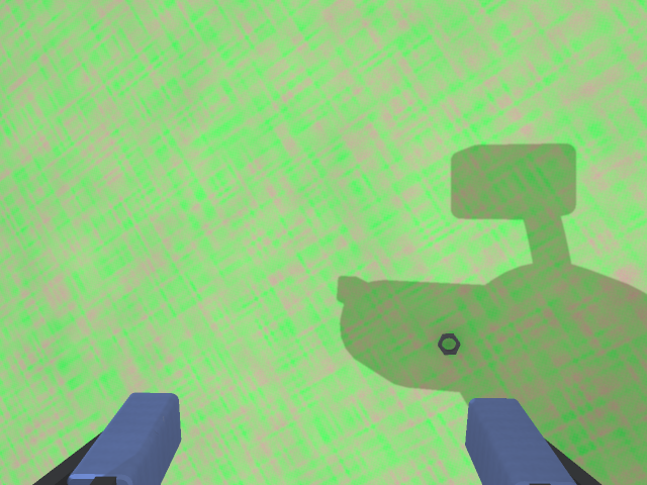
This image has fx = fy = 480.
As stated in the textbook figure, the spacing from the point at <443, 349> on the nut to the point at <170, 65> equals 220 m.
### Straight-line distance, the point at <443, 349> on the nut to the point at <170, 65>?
That 220 m doesn't fit this picture. I'd estimate 215 mm.

